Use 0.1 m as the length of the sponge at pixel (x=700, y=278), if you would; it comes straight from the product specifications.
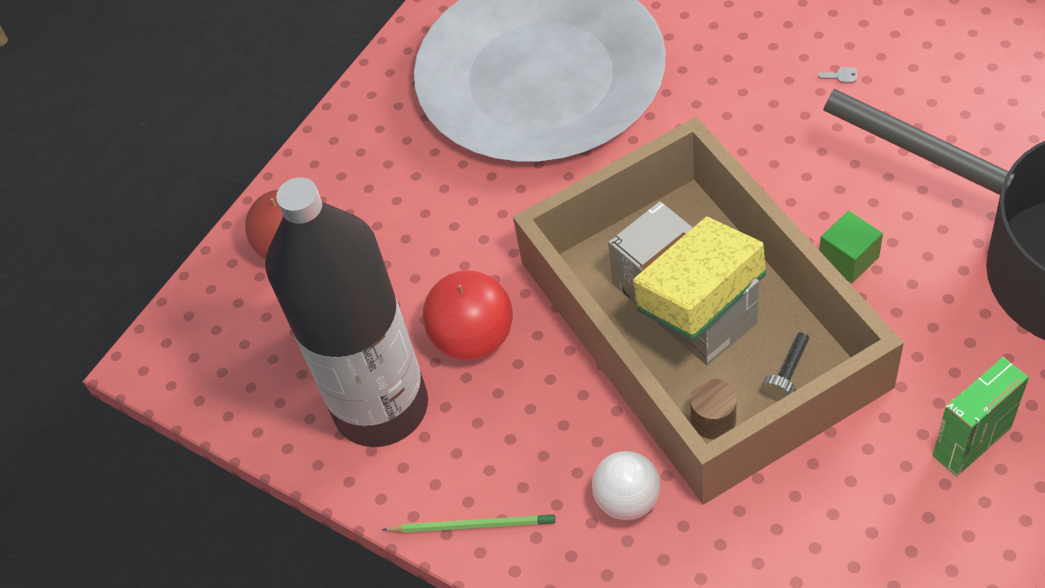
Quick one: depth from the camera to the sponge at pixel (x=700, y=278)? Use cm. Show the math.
Real size = 10.0 cm (your figure)
Edges: (653, 319), (746, 234)
Size in the image = √((746 − 653)² + (319 − 234)²) = 126 px
Focal length ≈ 1450 px
Distance = focal length × real size / size in the image = 1450 × 10.0 / 126 = 115.1 cm
